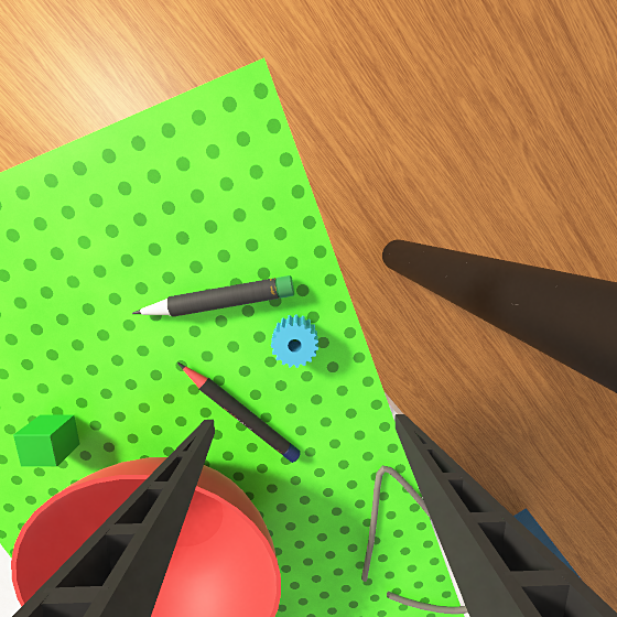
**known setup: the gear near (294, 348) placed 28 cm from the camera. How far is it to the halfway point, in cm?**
14 cm.

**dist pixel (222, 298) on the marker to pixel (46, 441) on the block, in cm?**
Roughly 19 cm.

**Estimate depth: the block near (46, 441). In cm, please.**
Roughly 28.2 cm.

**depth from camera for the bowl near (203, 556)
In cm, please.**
Roughly 34.4 cm.

